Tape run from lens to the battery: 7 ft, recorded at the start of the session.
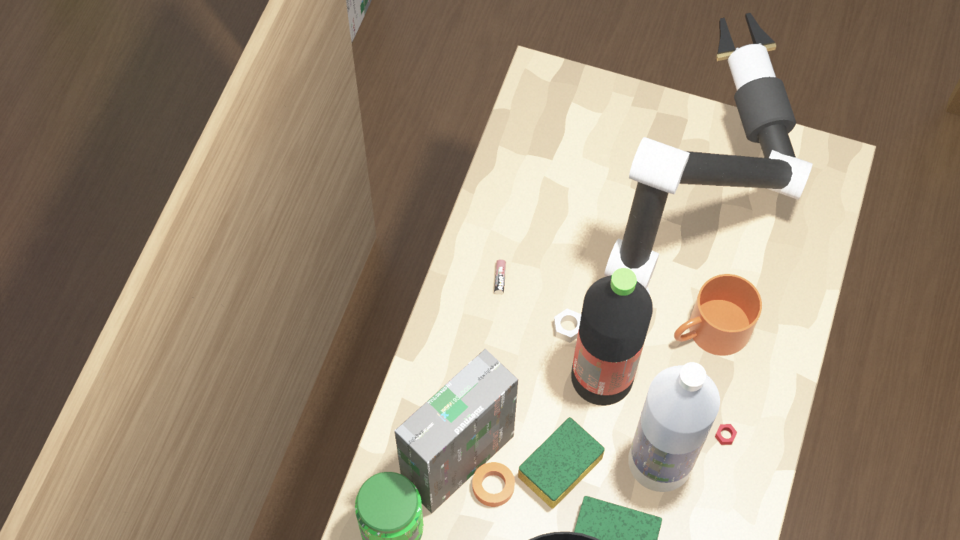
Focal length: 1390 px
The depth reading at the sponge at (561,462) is 6 ft.
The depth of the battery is 7 ft.
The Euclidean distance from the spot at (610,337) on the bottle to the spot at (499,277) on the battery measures 1 ft.
